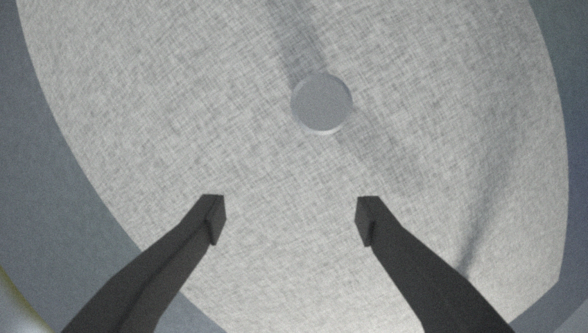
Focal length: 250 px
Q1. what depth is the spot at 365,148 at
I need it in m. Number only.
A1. 0.35

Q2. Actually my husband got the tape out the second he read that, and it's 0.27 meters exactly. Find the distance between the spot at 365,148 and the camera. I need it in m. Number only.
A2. 0.27

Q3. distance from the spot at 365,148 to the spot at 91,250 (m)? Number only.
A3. 1.39

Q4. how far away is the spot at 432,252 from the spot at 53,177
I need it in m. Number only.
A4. 1.45

